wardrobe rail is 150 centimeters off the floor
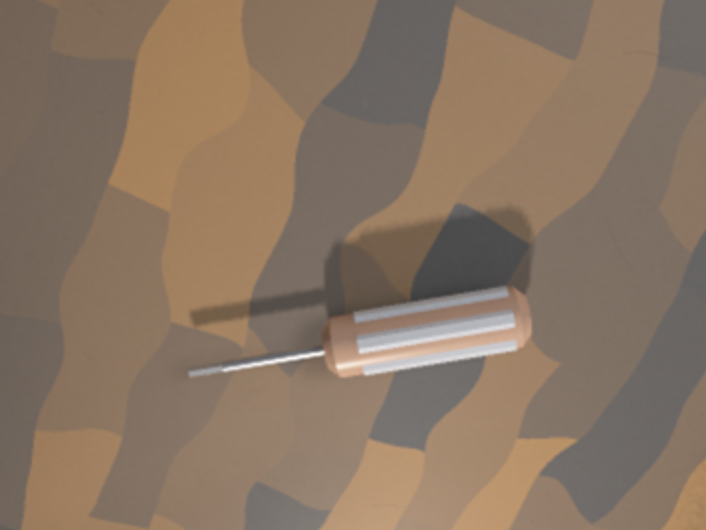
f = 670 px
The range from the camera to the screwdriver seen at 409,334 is 18 centimeters.
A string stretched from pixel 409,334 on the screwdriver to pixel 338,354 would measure 2 centimeters.
